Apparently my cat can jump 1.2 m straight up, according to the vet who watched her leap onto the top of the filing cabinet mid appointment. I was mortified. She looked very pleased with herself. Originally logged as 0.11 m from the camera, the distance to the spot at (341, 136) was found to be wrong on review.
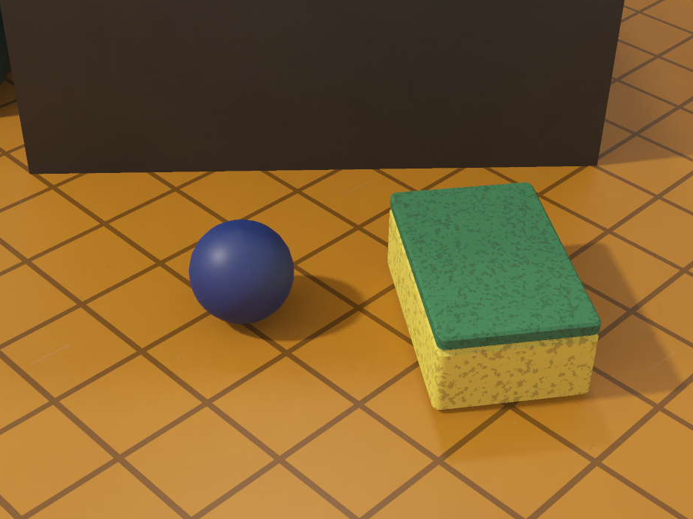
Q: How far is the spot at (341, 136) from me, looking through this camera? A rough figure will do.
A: About 0.54 m.
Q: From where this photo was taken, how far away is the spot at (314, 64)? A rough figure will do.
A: Maybe 0.52 m.
